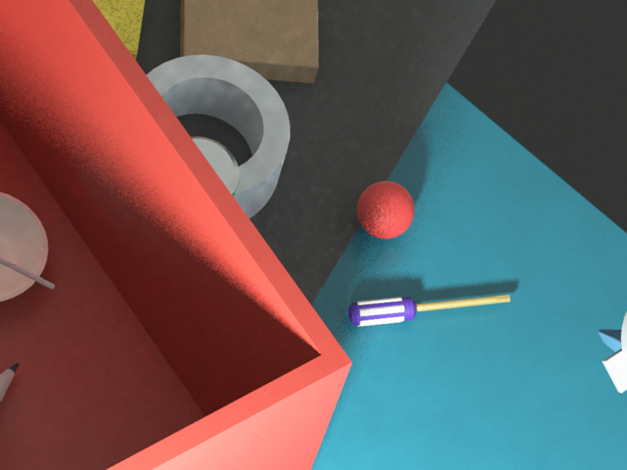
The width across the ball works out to 0.04 meters.
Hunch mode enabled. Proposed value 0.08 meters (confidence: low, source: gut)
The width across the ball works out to 0.04 meters.
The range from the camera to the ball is 2.14 meters.
